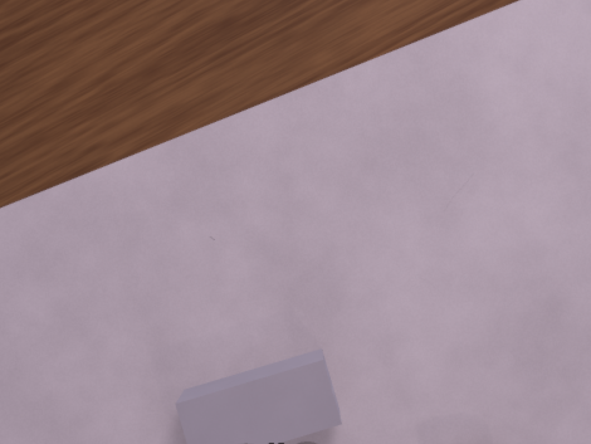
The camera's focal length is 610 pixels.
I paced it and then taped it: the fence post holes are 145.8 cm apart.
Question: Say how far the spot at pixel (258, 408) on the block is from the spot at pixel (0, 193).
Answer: approx 14.3 cm

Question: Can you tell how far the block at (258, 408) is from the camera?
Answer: The block at (258, 408) sits about 25 cm away.

